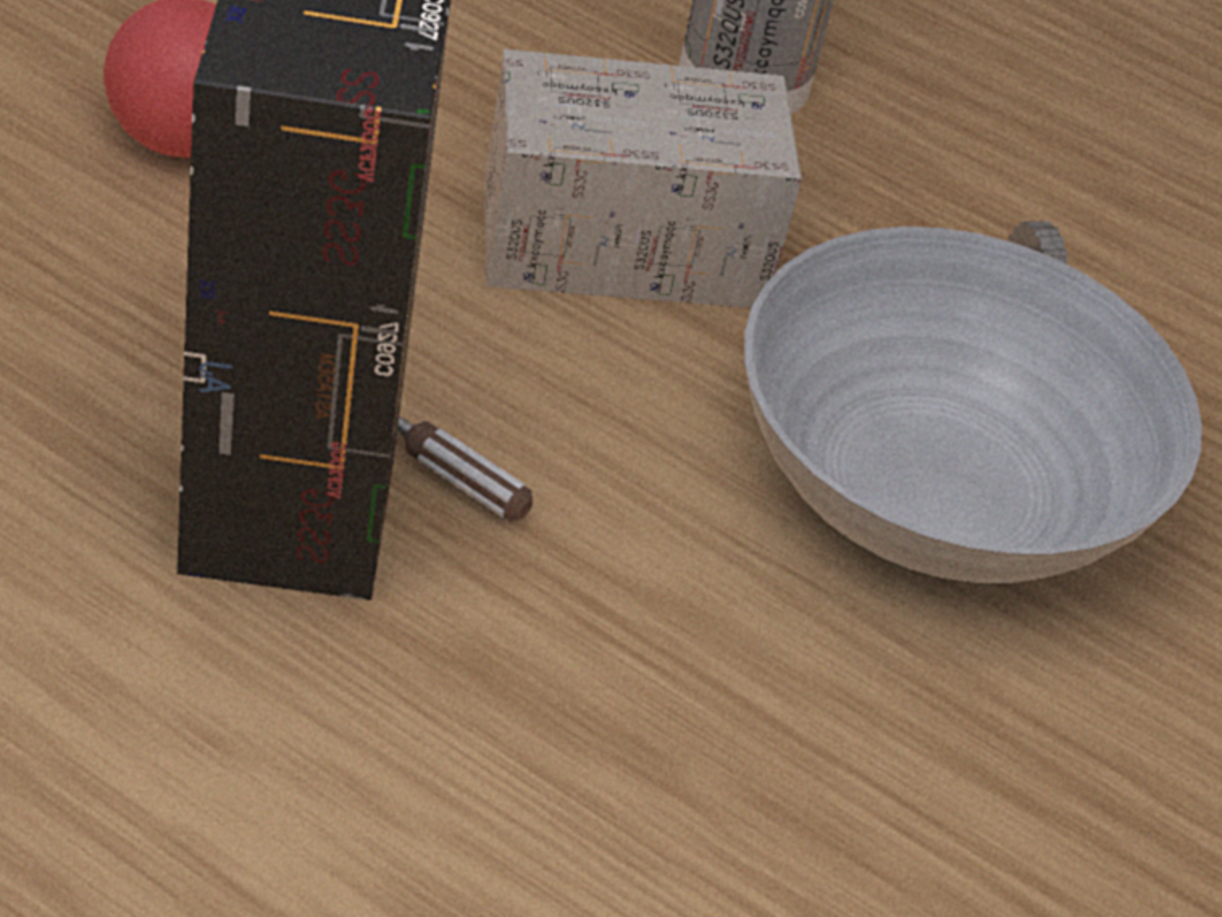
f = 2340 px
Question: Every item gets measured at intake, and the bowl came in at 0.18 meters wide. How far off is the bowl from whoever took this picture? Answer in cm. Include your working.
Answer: Physical size ≈ 18.0 cm (given)
Opposite edges: (744, 333), (1189, 481)
Size in pixels = sqrt((1189 - 744)^2 + (481 - 333)^2) = 469 px
Depth = focal length * physical size / size in pixels = 2340 * 18.0 / 469 = 89.8 cm
